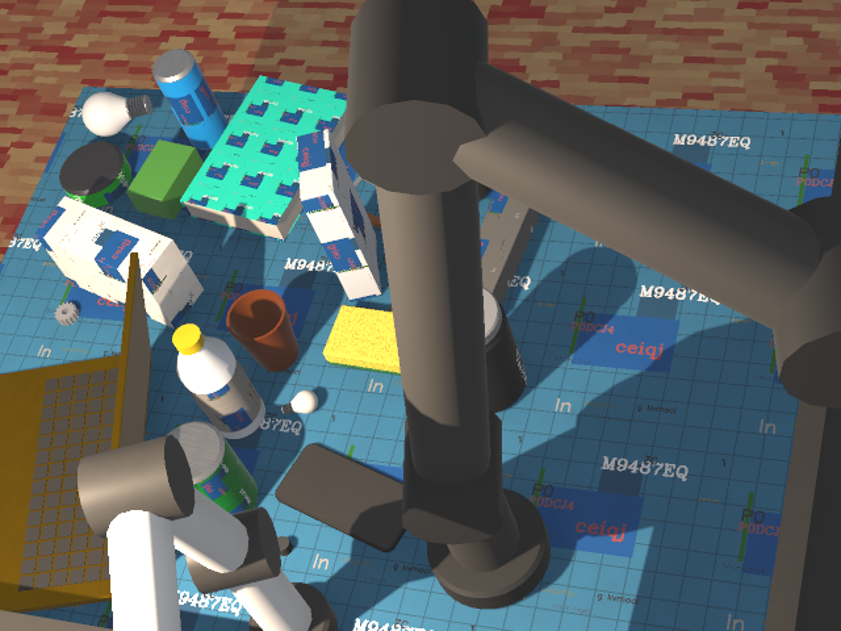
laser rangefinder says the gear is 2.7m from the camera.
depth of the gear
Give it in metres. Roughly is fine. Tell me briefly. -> 2.7m from the camera.
